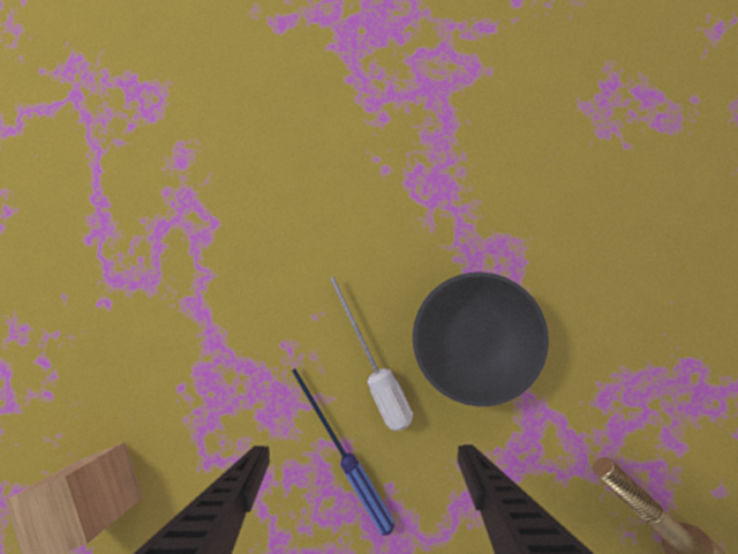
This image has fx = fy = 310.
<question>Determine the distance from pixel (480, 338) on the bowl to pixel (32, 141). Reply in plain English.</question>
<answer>Roughly 43 cm.</answer>
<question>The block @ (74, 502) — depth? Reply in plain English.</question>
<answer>The depth is 21.3 cm.</answer>
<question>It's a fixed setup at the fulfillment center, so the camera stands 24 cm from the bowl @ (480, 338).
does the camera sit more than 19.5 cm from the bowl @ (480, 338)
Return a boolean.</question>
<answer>True</answer>
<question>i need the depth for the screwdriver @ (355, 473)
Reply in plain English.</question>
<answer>Depth: 23.3 cm.</answer>
